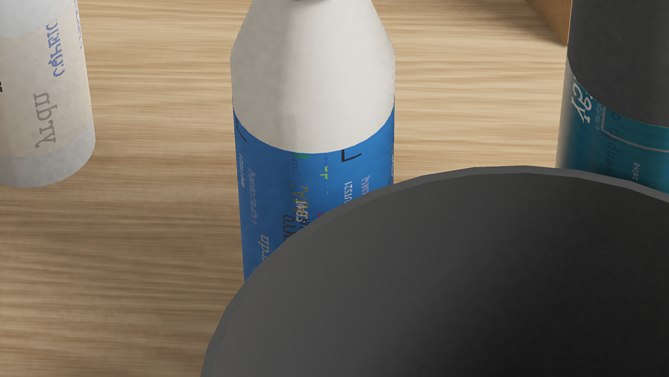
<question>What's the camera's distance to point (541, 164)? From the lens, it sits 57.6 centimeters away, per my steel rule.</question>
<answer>57.6 centimeters</answer>
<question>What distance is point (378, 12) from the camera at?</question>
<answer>62.6 centimeters</answer>
